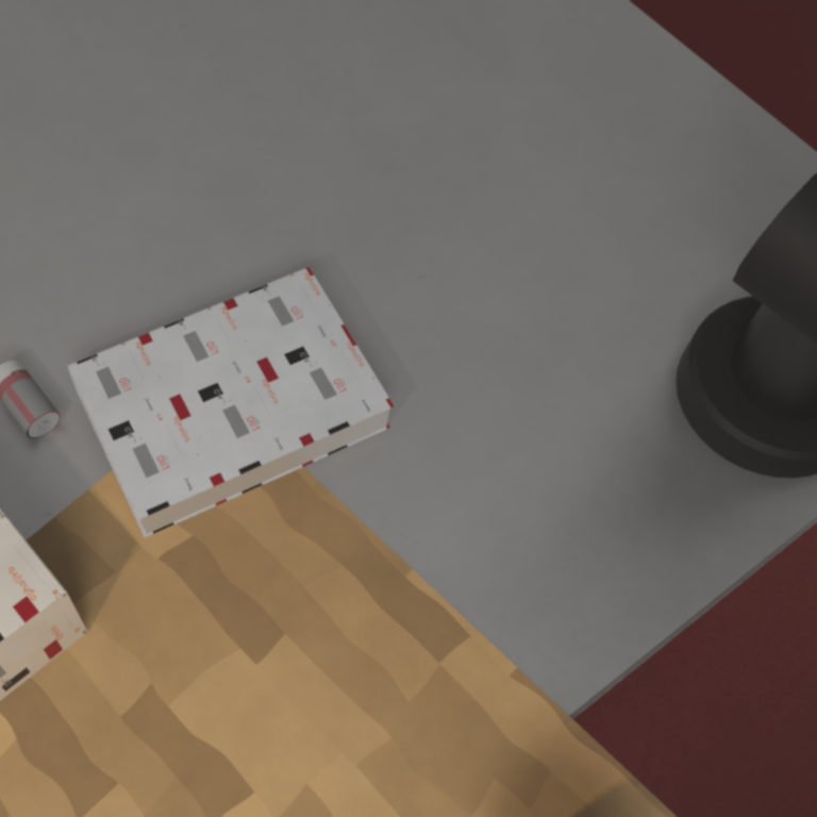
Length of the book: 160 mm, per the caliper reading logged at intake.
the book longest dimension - 160 mm
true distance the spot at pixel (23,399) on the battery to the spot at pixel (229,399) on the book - 121 mm
